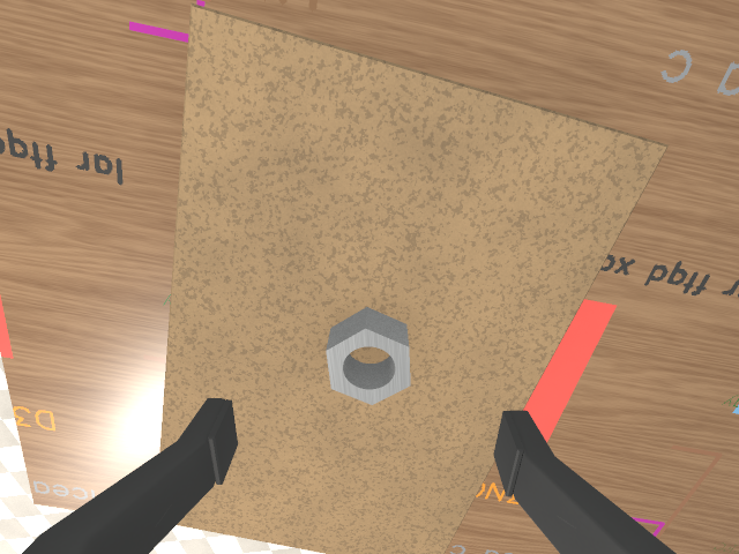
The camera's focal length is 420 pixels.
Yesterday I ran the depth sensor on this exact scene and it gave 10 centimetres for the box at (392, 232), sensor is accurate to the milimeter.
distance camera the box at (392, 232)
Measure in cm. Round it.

10 centimetres

